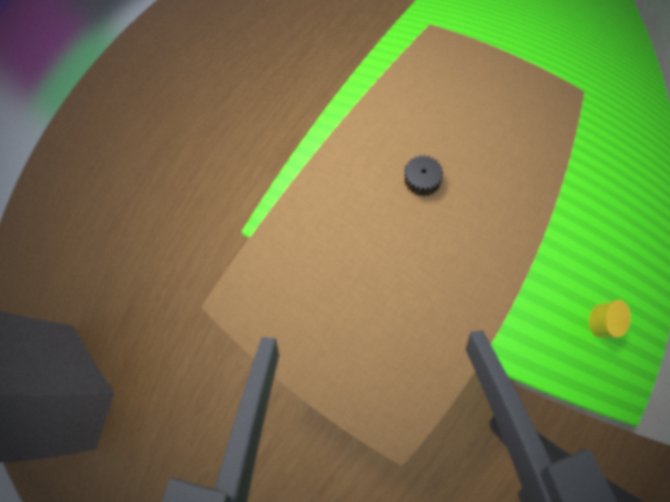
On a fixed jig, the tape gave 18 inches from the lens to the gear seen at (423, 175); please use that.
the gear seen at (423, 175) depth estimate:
18 inches.
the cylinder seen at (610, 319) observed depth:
12.2 inches.
